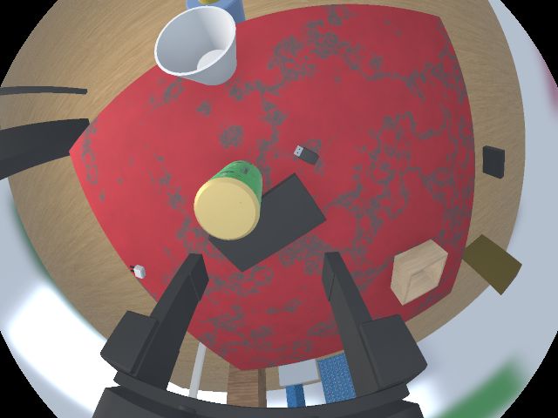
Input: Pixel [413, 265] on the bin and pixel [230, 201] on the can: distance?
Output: 0.387 m
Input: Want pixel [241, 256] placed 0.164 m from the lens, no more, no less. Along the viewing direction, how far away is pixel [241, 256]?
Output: 0.312 m
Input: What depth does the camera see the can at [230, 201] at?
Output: 0.17 m
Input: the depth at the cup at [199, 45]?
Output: 0.176 m
